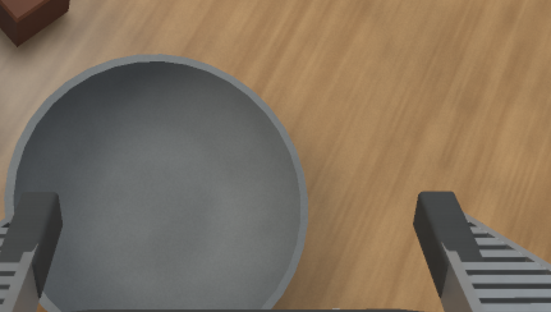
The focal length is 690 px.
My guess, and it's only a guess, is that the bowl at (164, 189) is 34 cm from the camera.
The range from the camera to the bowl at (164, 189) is 28 cm.
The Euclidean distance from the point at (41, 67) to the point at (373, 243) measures 16 cm.
